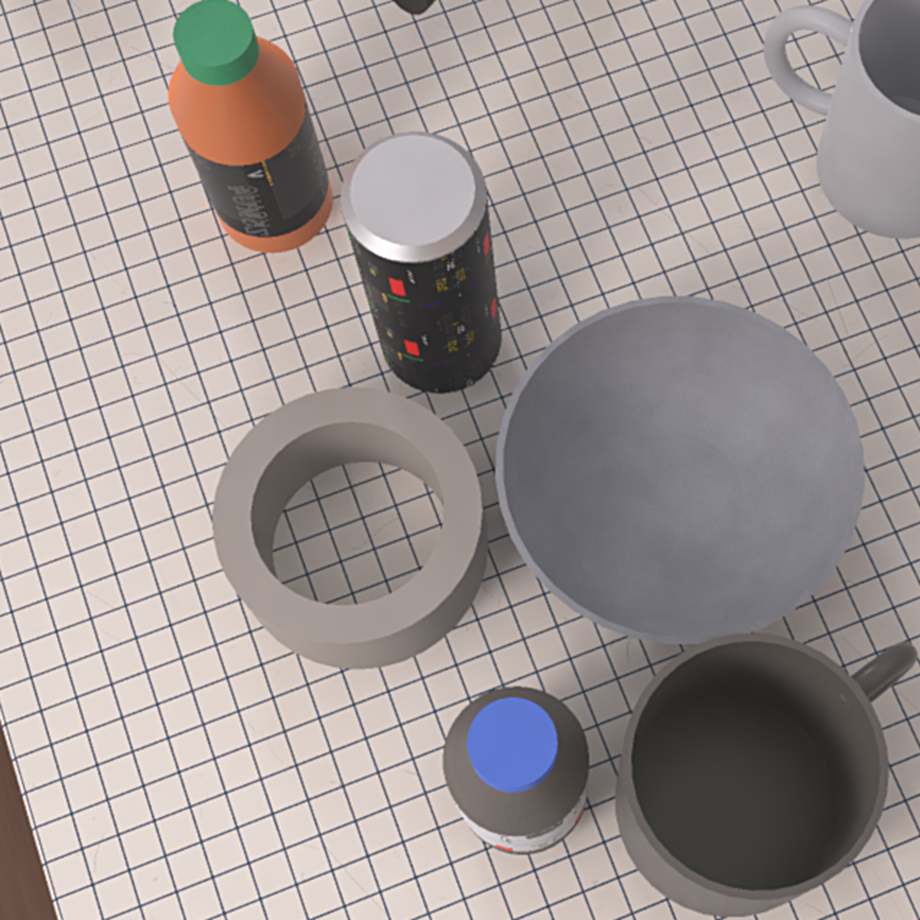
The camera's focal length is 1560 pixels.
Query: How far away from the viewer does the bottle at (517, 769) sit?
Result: 51.9 centimeters
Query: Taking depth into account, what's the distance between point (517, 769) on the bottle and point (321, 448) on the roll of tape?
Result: 19.2 centimeters
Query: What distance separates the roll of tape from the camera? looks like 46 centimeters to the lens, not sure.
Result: 64.8 centimeters
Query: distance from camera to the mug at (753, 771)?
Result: 63.1 centimeters
